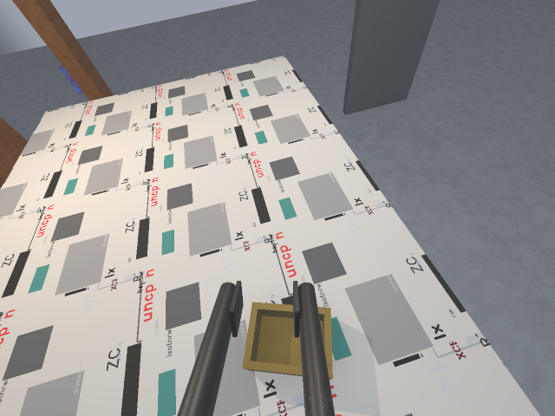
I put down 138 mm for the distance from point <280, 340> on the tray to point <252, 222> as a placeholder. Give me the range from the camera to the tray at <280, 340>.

~304 mm

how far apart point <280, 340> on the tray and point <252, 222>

~187 mm

